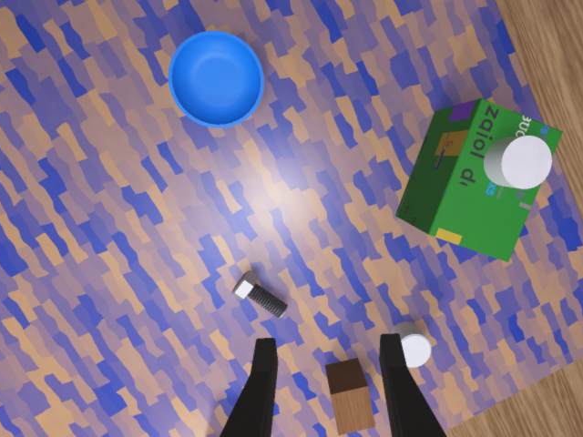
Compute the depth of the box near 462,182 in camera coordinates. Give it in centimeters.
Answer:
Along the camera's viewing axis, the box near 462,182 is 29.7 cm out.
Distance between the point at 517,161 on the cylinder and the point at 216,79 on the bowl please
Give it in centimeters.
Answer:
A straight line from the point at 517,161 on the cylinder to the point at 216,79 on the bowl would be 25.4 cm long.
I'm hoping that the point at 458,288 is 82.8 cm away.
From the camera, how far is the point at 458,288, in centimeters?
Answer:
Seen from the camera, the point at 458,288 lies at a depth of 41 cm.
